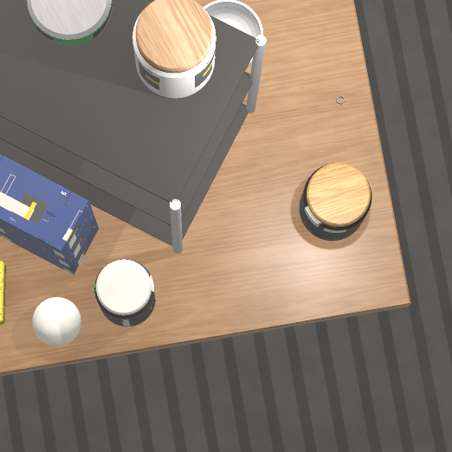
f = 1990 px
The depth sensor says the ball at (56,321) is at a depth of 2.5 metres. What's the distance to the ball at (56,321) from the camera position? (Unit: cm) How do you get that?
Distance from the camera = 250.0 cm (as stated)
No estimate is needed, so the answer is 250.0 cm.
